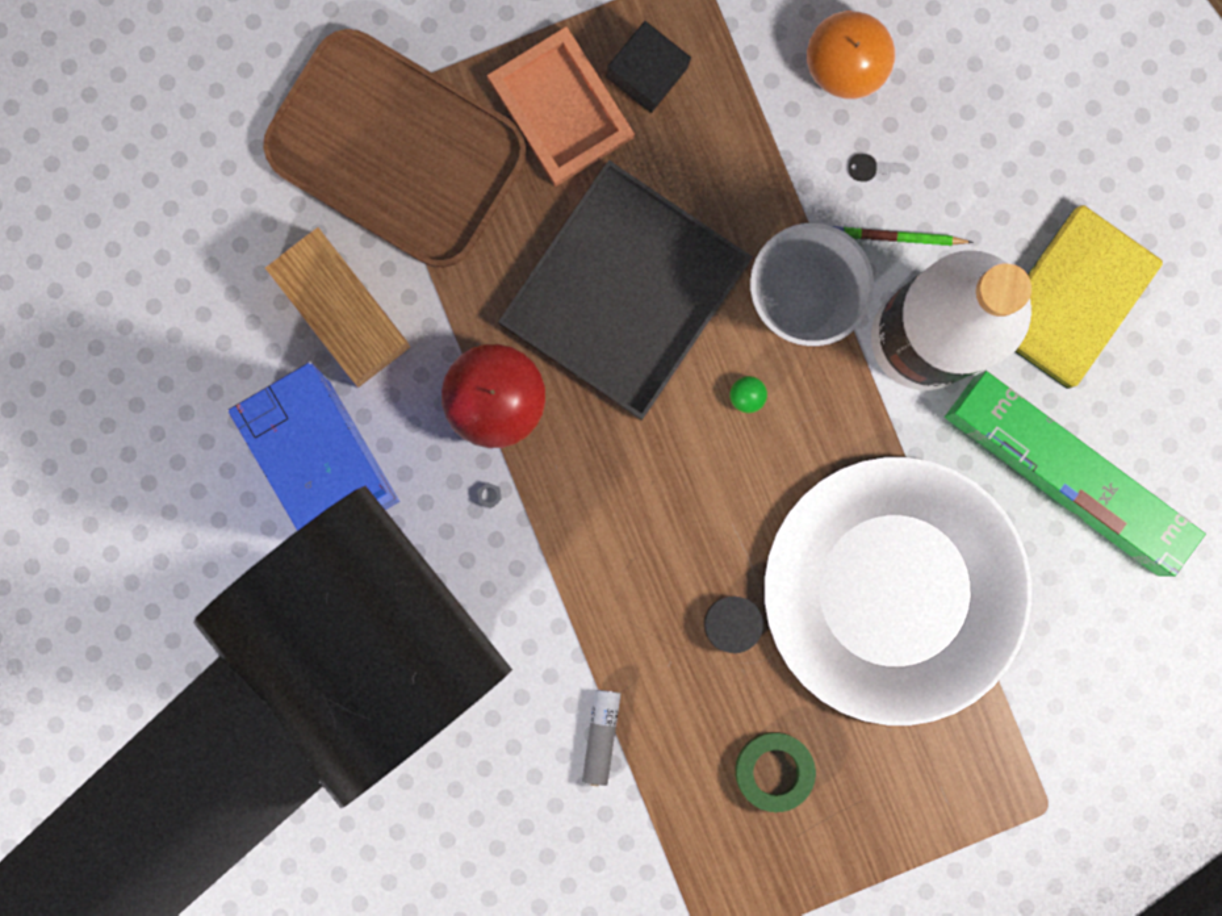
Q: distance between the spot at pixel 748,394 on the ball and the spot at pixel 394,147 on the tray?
~0.31m

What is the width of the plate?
Close to 0.18m.

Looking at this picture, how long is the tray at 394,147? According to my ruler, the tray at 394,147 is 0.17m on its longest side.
The stated value is 0.17m.

